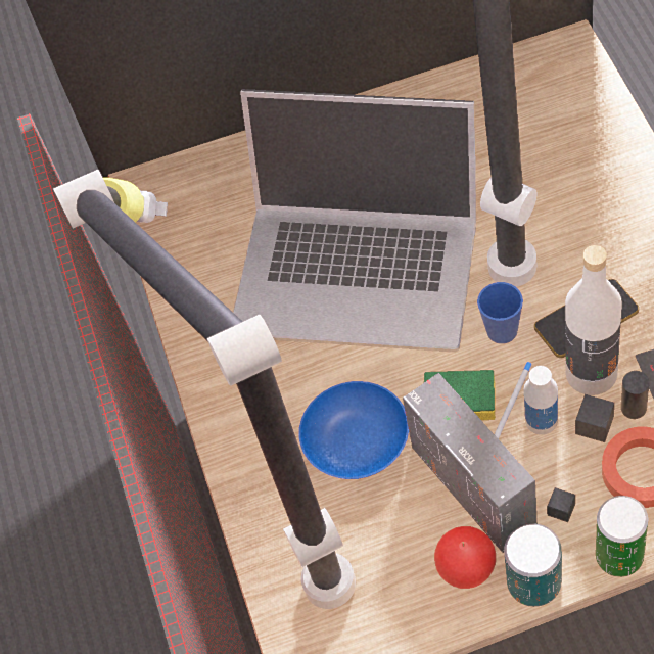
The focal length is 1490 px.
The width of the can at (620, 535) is 0.06m.
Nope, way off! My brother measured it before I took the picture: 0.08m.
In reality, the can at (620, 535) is 0.08m wide.
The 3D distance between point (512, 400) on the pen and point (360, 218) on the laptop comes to 0.5m.
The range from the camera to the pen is 2.67m.
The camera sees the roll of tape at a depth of 2.59m.
